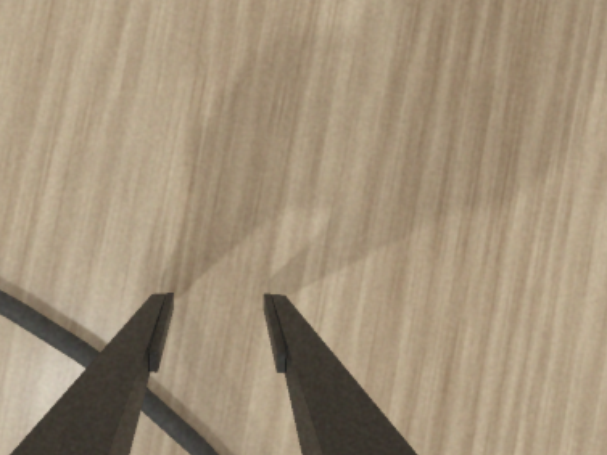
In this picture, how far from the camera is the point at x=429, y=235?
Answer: 0.144 meters
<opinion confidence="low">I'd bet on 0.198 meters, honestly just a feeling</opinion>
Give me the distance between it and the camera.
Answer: 0.144 meters
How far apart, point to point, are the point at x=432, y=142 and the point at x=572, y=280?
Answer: 0.07 meters
